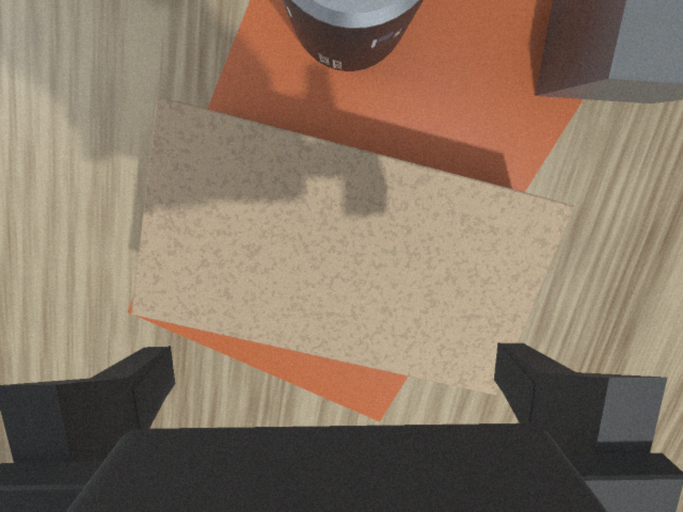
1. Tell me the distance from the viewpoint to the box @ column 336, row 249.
21.2 centimeters
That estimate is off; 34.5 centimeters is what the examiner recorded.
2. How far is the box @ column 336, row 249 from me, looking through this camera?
34.5 centimeters
